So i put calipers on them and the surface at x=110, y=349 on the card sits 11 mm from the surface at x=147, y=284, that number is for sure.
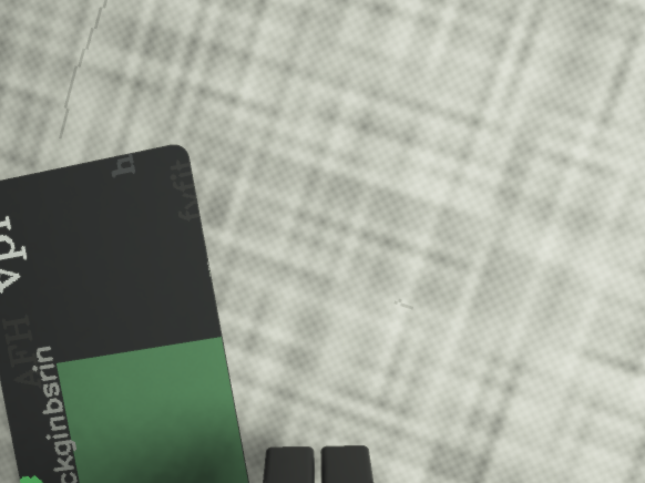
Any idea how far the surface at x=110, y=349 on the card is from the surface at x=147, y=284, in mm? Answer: 11 mm.
